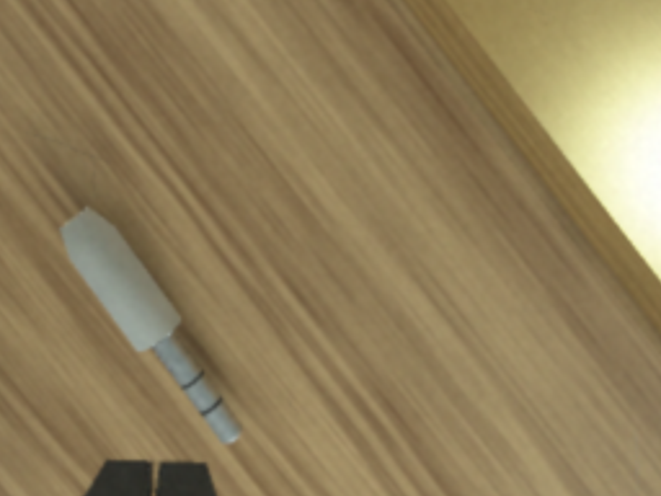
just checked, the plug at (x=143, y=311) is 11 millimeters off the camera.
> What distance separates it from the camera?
11 millimeters can't be right. It looks like about 208 millimeters.
